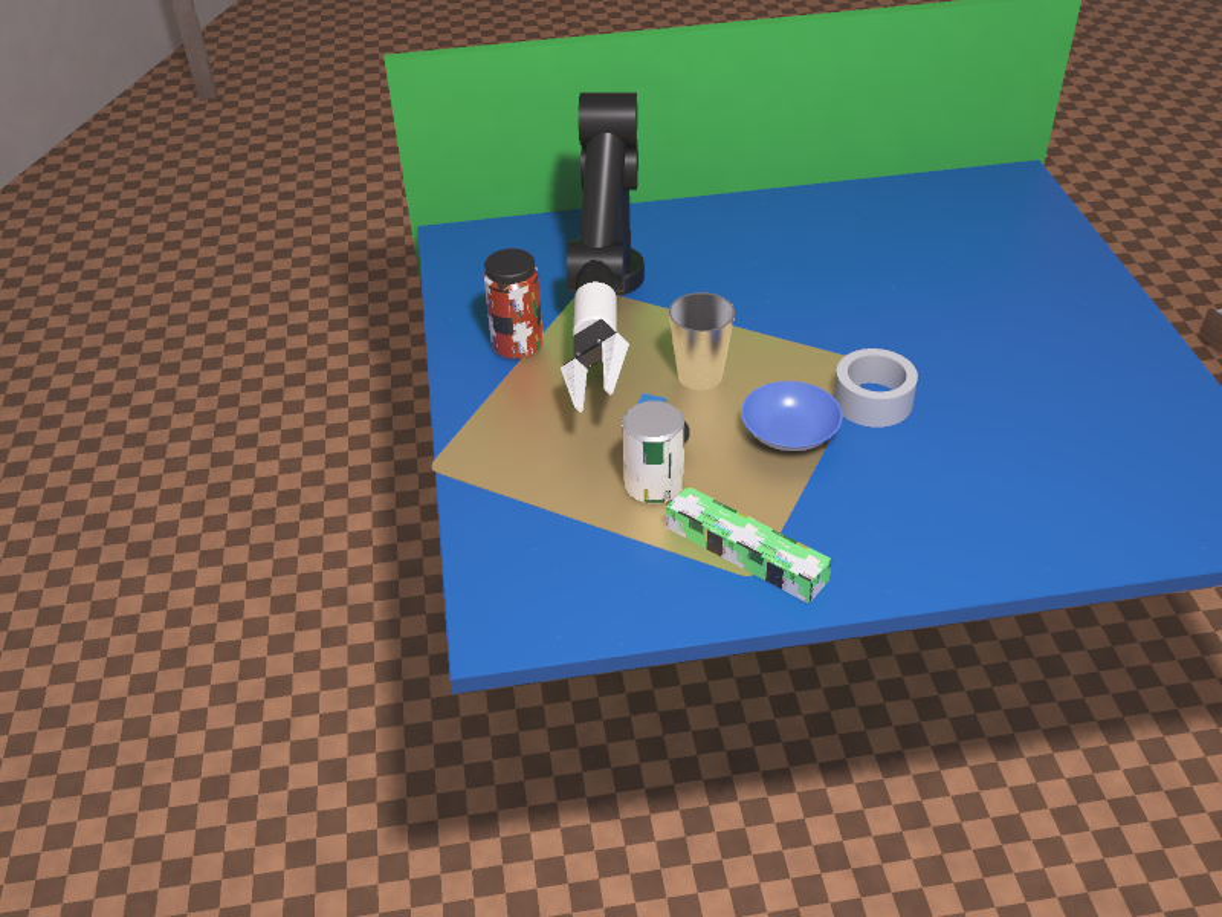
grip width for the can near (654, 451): 0.07 m.
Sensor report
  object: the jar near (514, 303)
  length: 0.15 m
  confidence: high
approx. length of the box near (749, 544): 0.2 m.
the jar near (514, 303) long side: 0.15 m.
